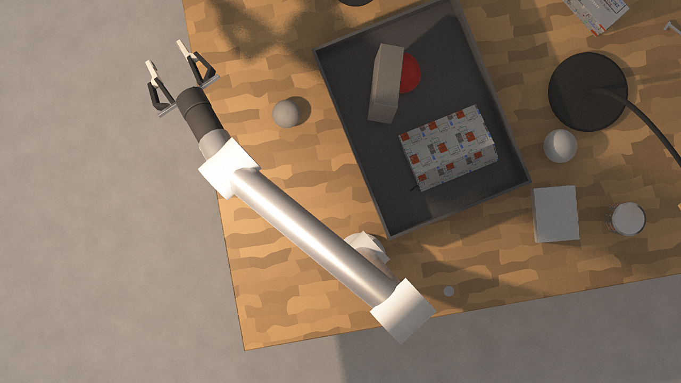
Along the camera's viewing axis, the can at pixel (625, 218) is 3.9 m out.
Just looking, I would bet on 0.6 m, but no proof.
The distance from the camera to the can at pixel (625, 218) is 3.9 m.
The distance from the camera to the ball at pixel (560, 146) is 4 m.
